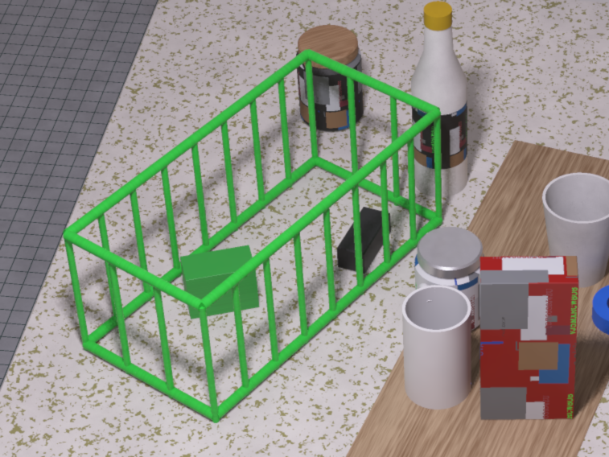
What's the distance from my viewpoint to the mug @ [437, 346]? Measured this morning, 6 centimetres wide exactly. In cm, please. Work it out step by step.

Physical size ≈ 6.0 cm (as stated)
Edges: (403, 347), (470, 345)
Size in pixels = √((470 − 403)² + (347 − 345)²) = 67 px
Focal length ≈ 2090 px
Distance from the camera = focal length × physical size ÷ size in pixels = 2090 × 6.0 ÷ 67 = 187.2 cm
